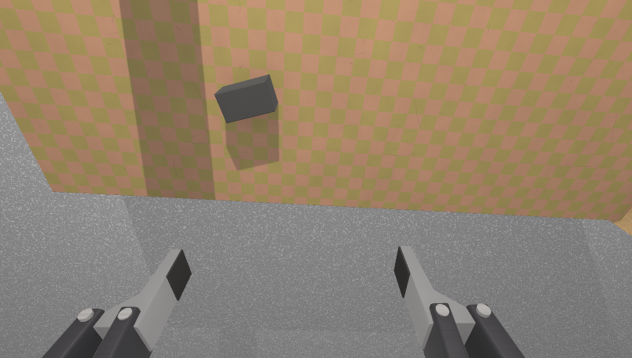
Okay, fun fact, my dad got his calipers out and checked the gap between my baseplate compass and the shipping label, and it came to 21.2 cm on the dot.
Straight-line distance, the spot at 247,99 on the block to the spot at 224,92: 2.9 cm.
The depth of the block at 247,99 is 33.7 cm.
